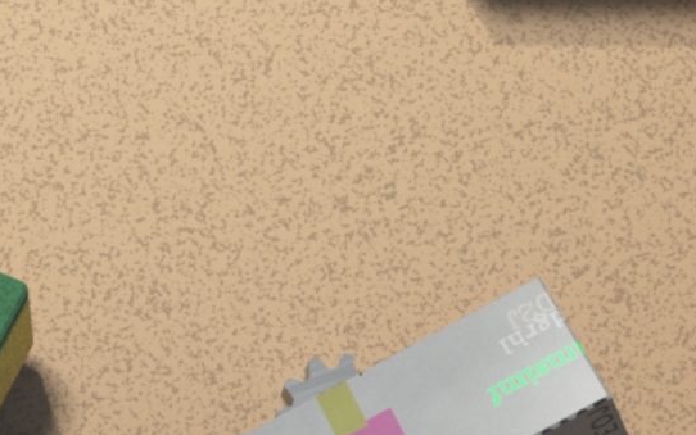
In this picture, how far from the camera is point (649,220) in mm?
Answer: ~738 millimetres
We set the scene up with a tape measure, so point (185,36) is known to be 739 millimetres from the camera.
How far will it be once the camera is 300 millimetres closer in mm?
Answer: 439 millimetres
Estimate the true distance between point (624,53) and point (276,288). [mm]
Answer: ~130 millimetres
